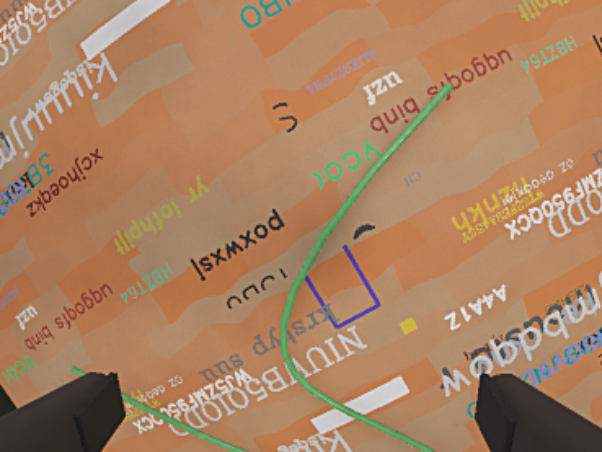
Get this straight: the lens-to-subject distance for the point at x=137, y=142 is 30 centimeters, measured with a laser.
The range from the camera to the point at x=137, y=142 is 30 centimeters.
